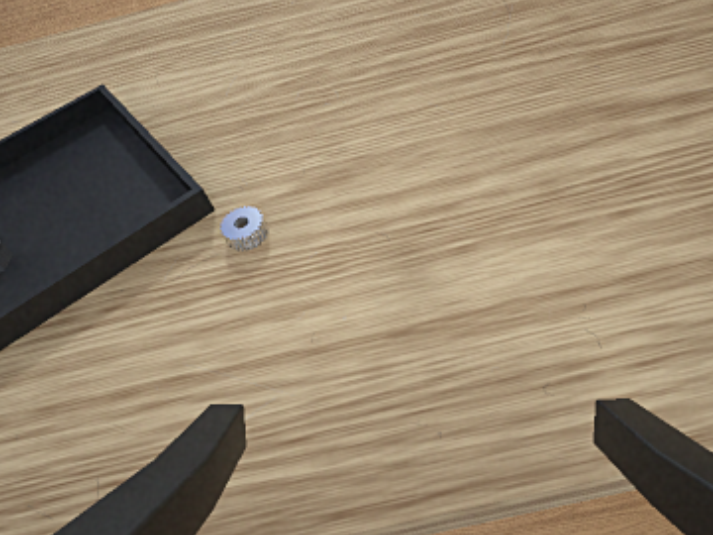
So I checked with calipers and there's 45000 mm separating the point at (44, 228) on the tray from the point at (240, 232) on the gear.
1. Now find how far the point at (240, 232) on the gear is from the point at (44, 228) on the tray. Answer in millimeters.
Roughly 164 mm. The 45000 mm figure must have the wrong number or unit.
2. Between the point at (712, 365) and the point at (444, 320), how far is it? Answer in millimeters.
126 mm.
